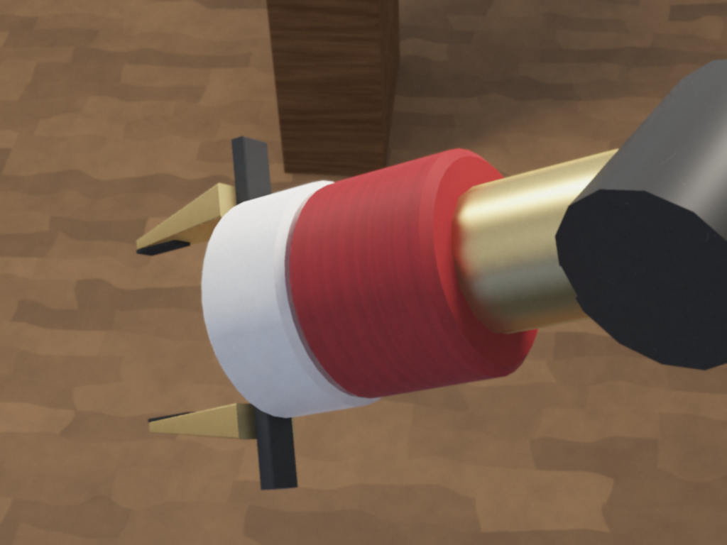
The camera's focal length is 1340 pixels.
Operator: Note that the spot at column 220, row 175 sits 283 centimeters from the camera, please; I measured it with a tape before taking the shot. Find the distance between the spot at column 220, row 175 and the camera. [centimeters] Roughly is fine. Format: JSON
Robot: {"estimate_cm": 283}
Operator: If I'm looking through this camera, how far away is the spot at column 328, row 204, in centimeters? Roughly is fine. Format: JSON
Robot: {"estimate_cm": 54}
